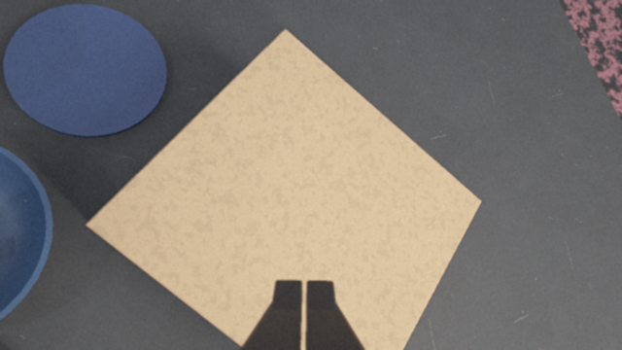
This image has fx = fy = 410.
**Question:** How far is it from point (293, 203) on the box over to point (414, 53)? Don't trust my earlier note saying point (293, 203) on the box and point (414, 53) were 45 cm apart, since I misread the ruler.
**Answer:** about 21.6 cm

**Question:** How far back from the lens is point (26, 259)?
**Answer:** about 21.9 cm

